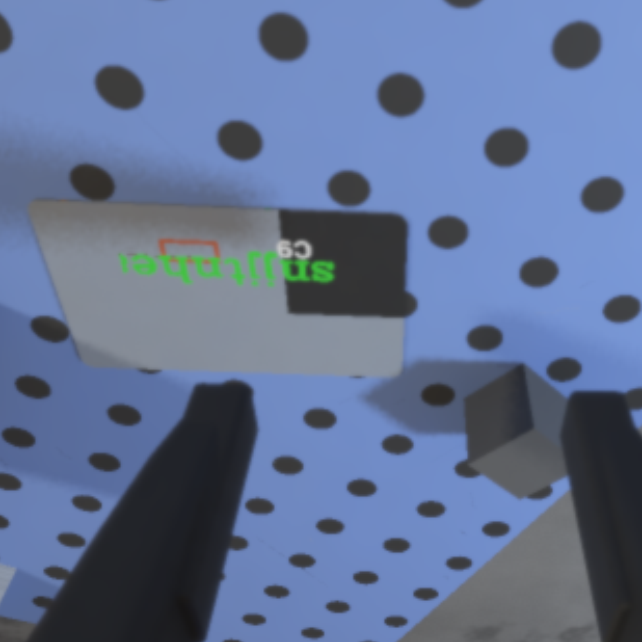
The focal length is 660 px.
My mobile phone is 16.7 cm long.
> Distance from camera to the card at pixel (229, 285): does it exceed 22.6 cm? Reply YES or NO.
NO.
